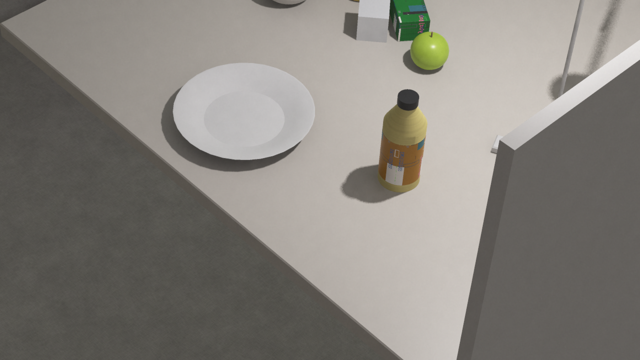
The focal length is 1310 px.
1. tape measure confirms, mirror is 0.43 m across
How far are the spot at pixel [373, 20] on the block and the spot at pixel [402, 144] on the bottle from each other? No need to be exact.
0.3 m.
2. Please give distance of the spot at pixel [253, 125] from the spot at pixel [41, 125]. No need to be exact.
1.3 m.
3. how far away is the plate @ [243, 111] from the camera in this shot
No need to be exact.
2 m.
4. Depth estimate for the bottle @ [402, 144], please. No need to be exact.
1.8 m.
